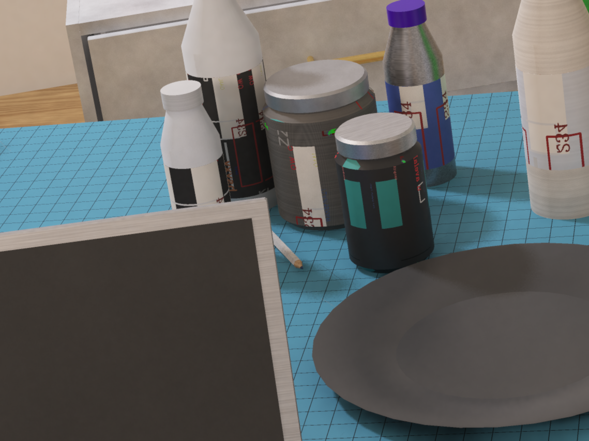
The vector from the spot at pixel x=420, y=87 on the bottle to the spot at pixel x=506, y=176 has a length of 10.2 cm.
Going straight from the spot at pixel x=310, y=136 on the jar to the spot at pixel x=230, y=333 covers 45.9 cm.
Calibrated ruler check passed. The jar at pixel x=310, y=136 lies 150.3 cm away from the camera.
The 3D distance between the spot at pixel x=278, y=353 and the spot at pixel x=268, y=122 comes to 47.8 cm.
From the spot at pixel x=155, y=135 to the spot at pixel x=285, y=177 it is 27.7 cm.
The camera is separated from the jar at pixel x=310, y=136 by 150.3 cm.
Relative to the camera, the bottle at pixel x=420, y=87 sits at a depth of 155.4 cm.
